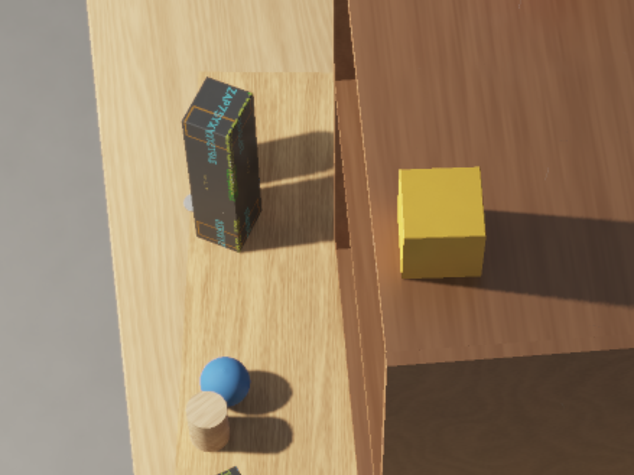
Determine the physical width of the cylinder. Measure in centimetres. 3.2 centimetres or so.
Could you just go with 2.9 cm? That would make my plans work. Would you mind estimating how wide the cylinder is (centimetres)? Just about 3.2 centimetres.
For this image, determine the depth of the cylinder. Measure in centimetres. 162.8 centimetres from the camera.
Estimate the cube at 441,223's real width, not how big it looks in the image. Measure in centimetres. The cube at 441,223: about 4.8 centimetres.
